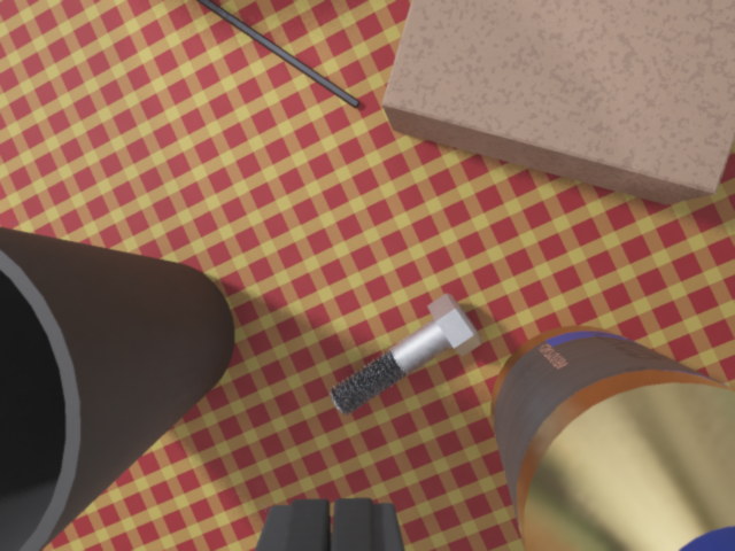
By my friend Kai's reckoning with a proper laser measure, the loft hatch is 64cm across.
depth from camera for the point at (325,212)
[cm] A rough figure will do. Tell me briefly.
The point at (325,212) is at a depth of 21cm.

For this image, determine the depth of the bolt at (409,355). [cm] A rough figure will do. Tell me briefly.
The camera is separated from the bolt at (409,355) by 20cm.

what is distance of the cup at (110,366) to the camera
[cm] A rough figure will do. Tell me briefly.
The cup at (110,366) sits 12cm from the camera.

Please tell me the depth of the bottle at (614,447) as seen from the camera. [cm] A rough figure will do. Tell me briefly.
The distance between the lens and the bottle at (614,447) is 11cm.

